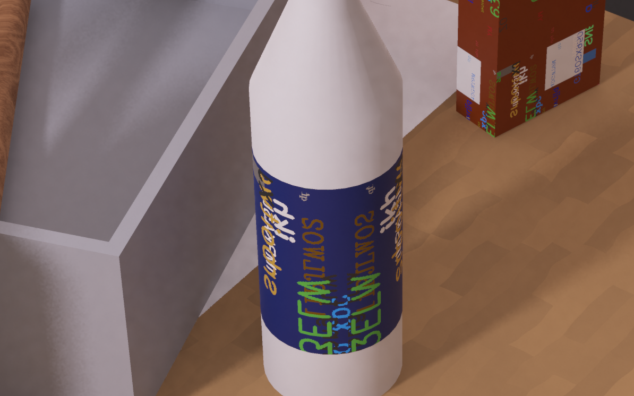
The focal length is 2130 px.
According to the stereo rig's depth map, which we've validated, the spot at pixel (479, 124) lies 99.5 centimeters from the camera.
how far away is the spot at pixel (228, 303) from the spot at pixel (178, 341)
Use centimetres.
3.6
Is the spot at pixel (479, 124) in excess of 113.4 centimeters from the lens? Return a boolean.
False
